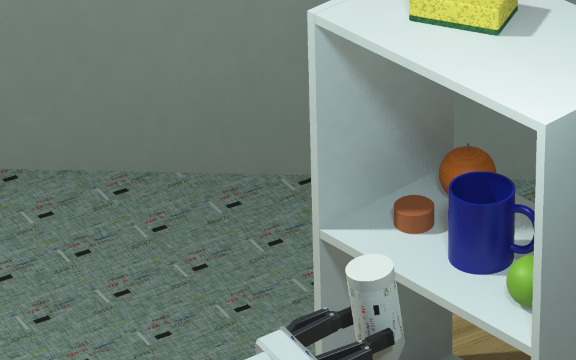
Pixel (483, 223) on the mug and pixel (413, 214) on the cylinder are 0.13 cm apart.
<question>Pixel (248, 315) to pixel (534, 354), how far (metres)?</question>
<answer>about 2.16 meters</answer>
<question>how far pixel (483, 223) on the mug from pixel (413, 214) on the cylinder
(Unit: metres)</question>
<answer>About 0.13 meters, going by the photo. Is 0.13 cm a typo?</answer>
